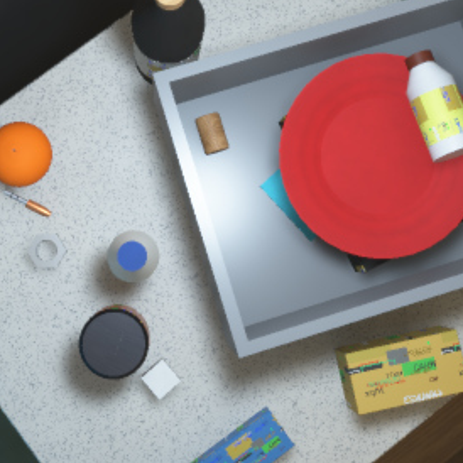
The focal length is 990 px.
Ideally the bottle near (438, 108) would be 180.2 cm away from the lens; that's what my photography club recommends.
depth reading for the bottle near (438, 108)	103.4 cm
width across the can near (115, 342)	7.5 cm
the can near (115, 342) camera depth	104.4 cm
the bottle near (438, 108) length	12 cm
